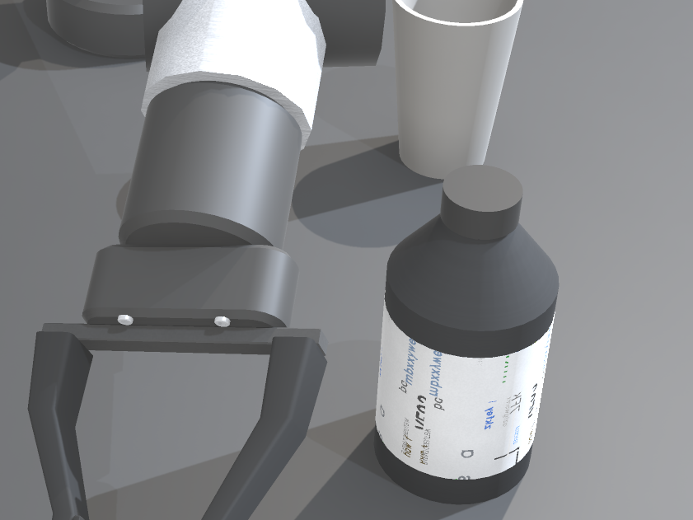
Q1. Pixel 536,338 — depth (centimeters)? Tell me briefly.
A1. Its depth is about 59.6 cm.

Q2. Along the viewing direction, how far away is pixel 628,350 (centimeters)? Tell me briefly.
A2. Roughly 71.9 cm from the viewpoint.

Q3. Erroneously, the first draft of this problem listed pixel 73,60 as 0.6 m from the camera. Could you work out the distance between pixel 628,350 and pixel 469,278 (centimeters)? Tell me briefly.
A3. That's roughly 16.7 cm.

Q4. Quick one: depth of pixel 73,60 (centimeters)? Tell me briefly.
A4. Looks like 89.8 cm.

